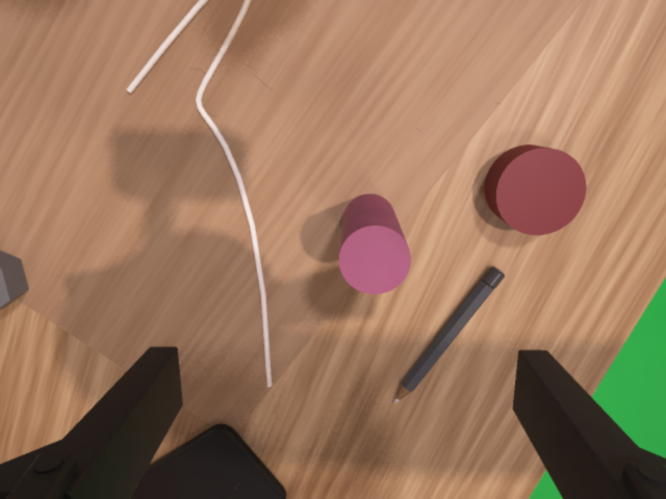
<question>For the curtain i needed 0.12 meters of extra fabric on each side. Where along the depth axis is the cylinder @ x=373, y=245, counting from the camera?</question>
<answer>It's about 0.195 meters away.</answer>
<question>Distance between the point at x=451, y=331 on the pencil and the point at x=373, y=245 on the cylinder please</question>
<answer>Roughly 0.107 meters.</answer>
